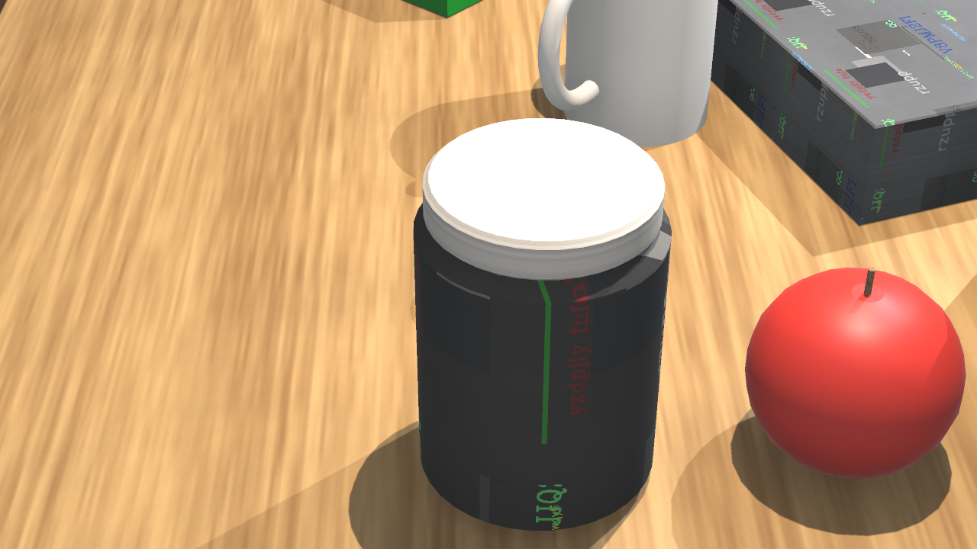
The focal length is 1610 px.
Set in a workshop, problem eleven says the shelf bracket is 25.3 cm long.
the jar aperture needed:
8.3 cm
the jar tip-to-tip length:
14.3 cm
